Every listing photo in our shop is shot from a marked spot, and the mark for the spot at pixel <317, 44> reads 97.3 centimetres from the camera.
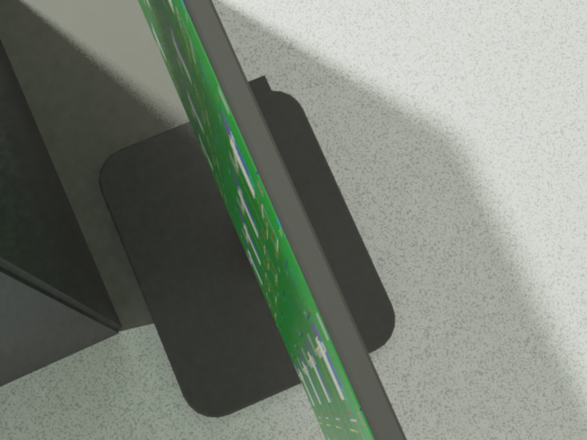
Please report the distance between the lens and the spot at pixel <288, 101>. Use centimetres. 94.6 centimetres
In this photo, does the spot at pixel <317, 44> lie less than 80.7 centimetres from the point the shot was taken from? nope
